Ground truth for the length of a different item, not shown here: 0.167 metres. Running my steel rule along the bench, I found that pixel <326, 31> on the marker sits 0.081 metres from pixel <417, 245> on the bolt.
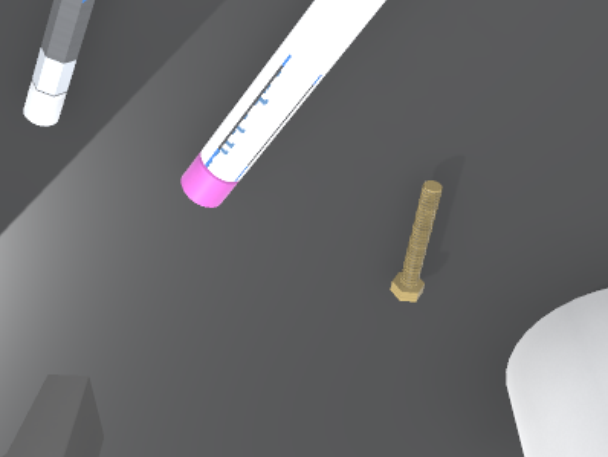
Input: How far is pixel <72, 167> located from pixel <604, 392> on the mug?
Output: Between pixel <604, 392> on the mug and pixel <72, 167>, the distance is 0.174 metres.
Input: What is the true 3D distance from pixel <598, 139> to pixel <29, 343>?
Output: The Euclidean distance from pixel <598, 139> to pixel <29, 343> measures 0.204 metres.
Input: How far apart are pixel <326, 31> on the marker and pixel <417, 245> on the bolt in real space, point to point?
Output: From pixel <326, 31> on the marker to pixel <417, 245> on the bolt it is 0.081 metres.
